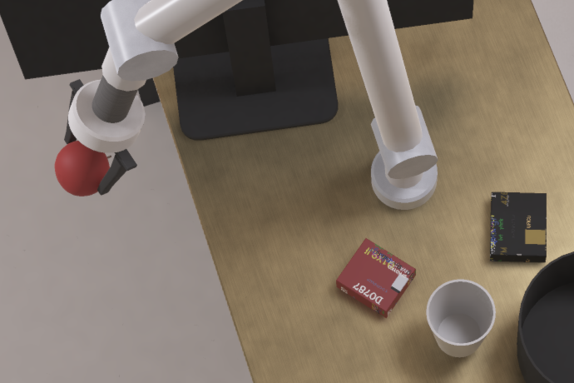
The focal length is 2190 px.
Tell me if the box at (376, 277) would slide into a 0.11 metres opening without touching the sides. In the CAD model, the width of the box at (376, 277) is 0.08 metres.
yes

